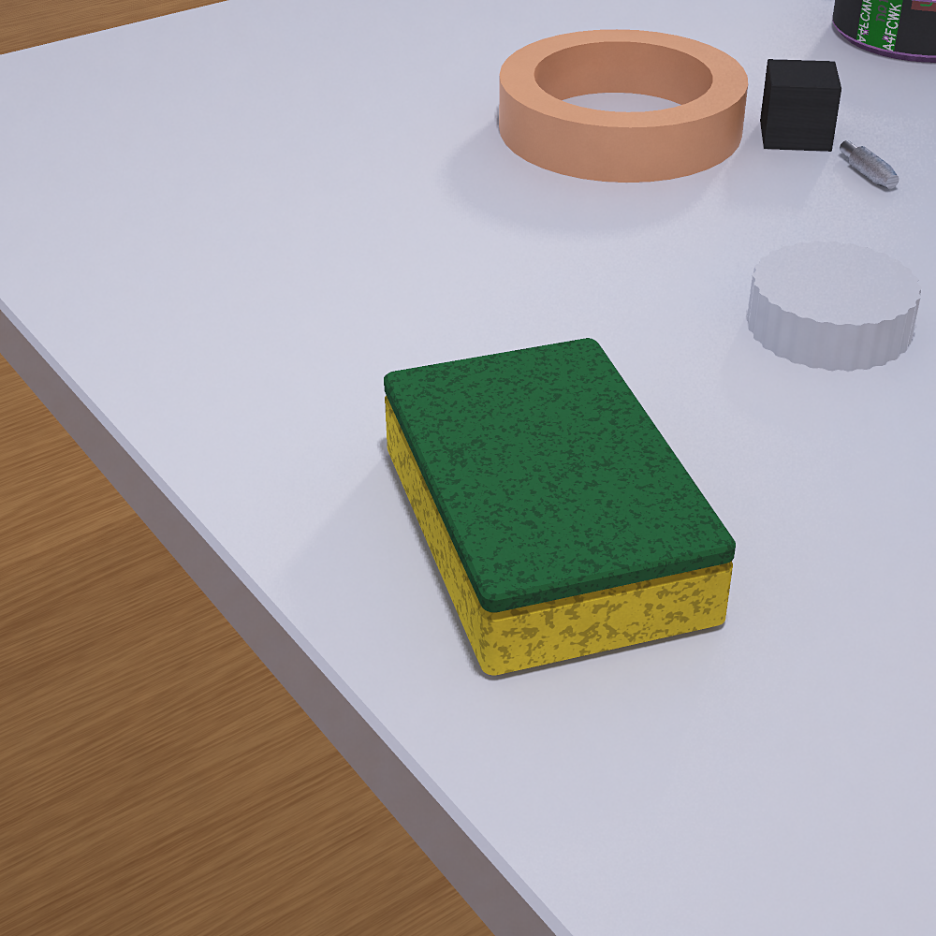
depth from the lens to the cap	47.9 cm
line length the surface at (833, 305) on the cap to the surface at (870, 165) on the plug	13.3 cm
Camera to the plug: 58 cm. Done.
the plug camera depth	58 cm
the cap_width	5.4 cm
